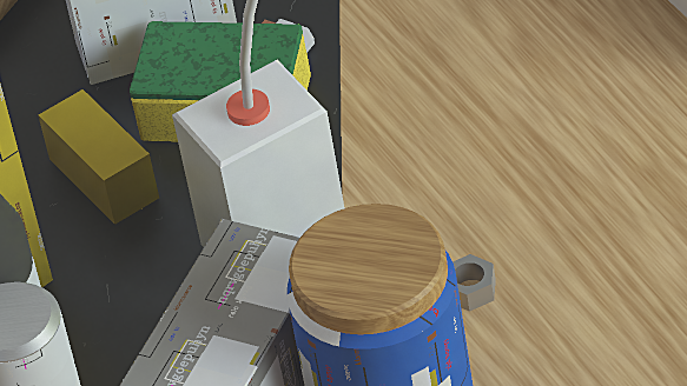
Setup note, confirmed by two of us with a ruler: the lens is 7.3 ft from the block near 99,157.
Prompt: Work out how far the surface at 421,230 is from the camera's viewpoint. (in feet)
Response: 6.7 ft

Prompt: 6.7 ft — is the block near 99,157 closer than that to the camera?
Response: No

